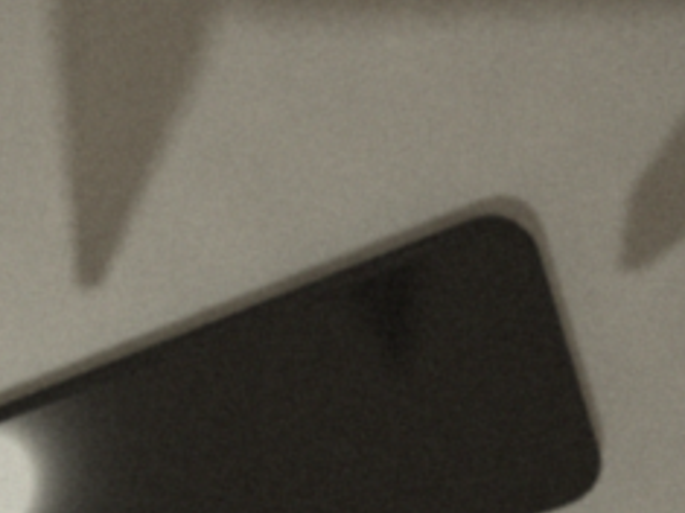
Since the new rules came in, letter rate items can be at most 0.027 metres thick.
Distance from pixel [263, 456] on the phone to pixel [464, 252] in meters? 0.066
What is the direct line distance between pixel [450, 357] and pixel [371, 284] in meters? 0.026
